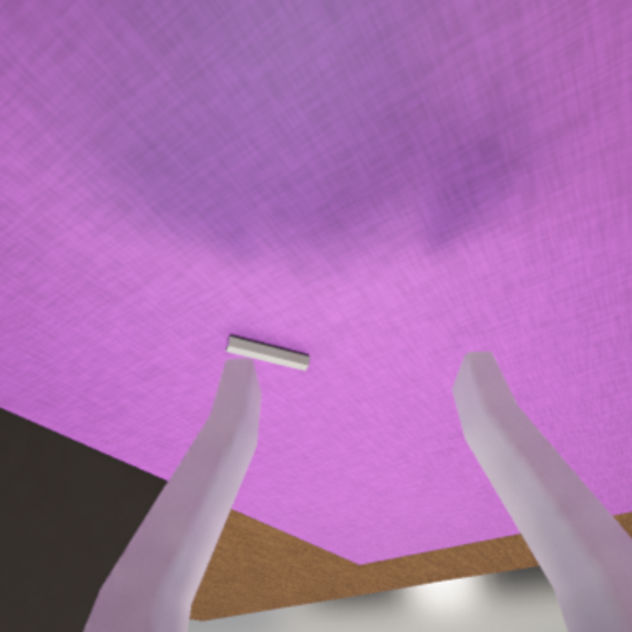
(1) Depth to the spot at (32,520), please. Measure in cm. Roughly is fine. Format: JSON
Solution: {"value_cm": 55}
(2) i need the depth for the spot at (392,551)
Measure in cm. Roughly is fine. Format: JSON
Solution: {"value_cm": 45}
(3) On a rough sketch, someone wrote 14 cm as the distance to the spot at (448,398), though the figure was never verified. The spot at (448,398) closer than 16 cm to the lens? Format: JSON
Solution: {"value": false}
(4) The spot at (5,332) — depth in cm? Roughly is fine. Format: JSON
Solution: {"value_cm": 19}
